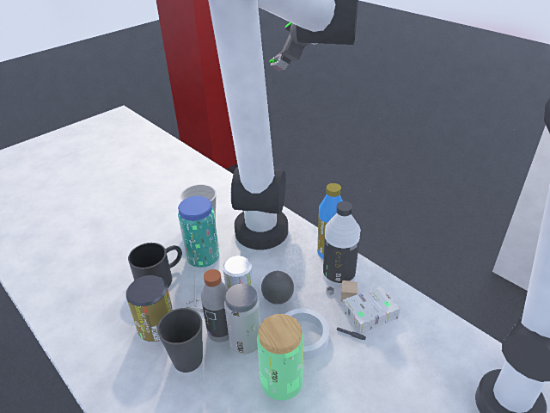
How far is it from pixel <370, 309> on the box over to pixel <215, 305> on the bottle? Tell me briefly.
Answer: Just about 30 centimeters.
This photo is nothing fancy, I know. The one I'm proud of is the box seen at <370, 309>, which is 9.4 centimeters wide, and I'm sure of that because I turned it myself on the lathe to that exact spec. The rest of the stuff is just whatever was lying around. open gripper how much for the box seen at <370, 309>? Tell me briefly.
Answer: 9.4 centimeters, as you mentioned.
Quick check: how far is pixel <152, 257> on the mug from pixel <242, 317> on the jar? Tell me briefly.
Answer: Straight line: 31.9 centimeters.
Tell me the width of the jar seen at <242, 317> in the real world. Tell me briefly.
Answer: 5.7 centimeters
